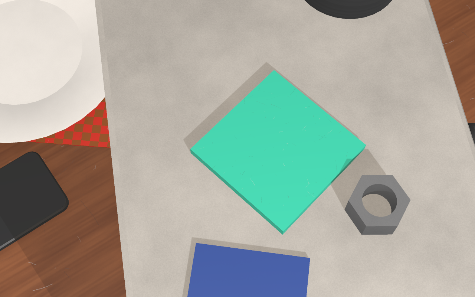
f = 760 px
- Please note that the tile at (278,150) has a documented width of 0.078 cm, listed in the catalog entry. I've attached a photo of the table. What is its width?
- It looks closer to 0.078 m, so I'd double-check that 0.078 cm.
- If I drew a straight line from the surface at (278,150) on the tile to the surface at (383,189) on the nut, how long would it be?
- Approx. 0.069 m
